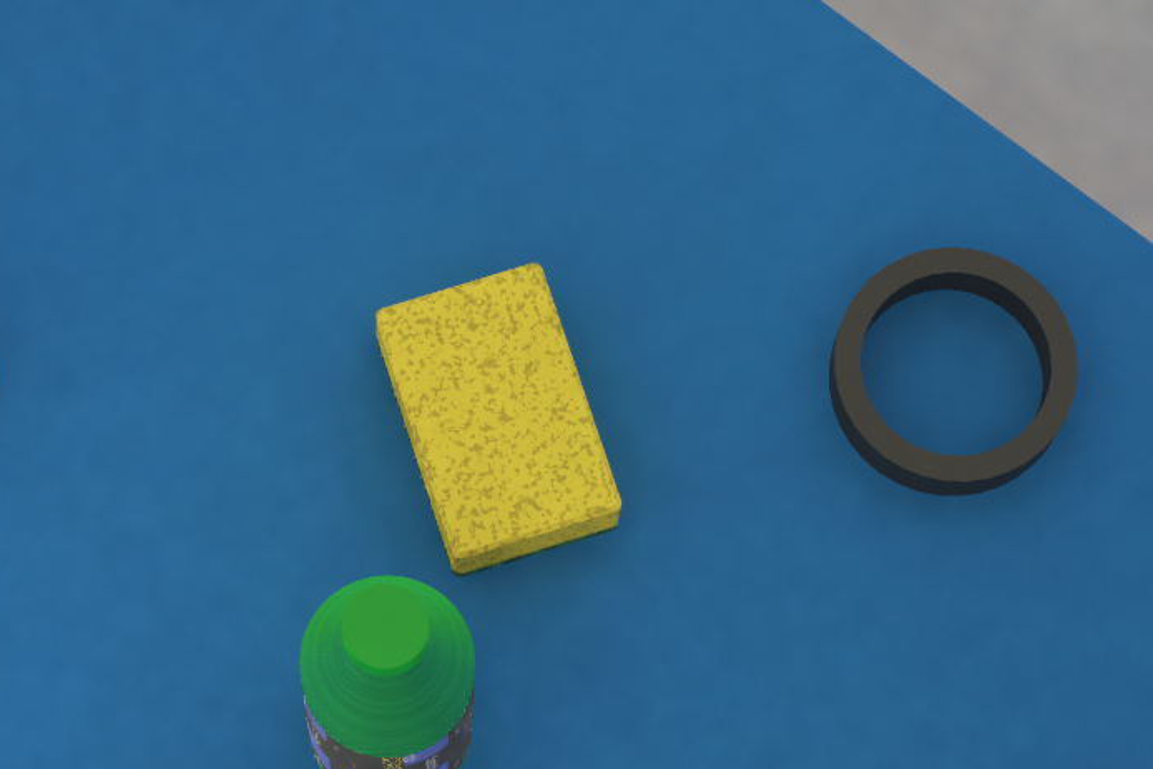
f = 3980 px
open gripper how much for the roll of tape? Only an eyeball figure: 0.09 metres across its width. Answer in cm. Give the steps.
Depth ≈ 158.2 cm
Edge pixels: (839, 326), (1066, 417)
Size in pixels = √((1066 - 839)² + (417 - 326)²) = 245 px
Real size = depth × size in pixels / focal length = 158.2 × 245 / 3980 = 9.7 cm
